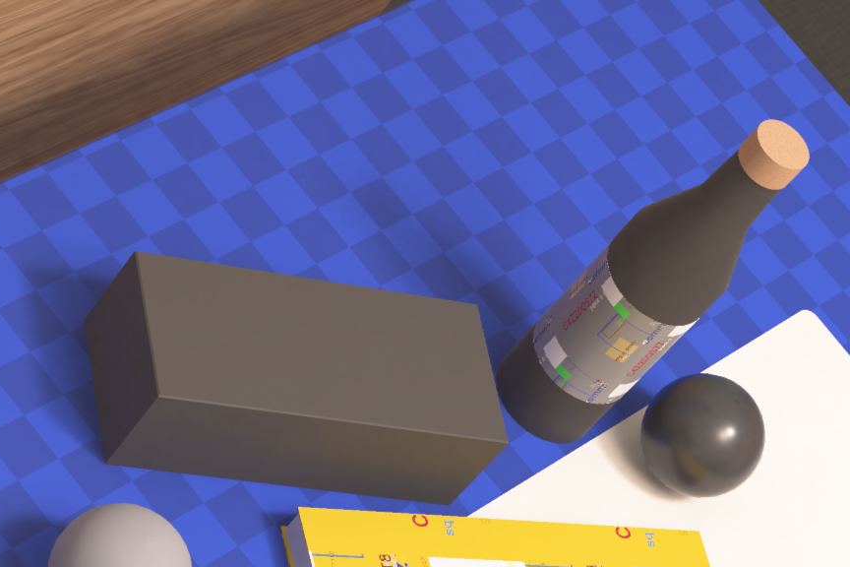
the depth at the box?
153 cm
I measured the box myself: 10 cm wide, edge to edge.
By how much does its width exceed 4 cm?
6 cm
